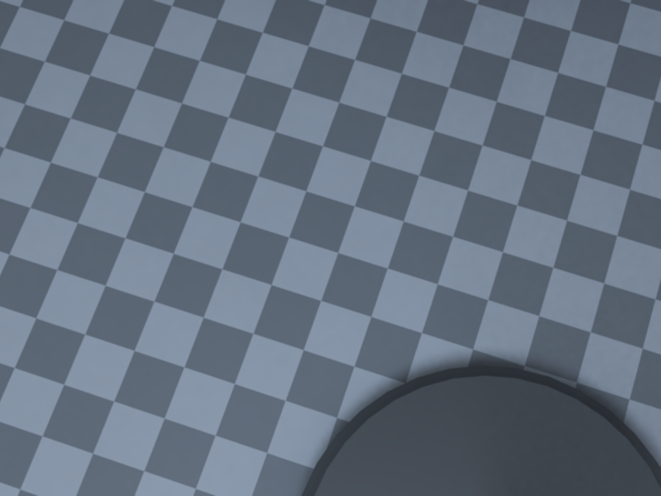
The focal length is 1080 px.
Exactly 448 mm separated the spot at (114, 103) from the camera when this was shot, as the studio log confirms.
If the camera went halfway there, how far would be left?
224 mm.
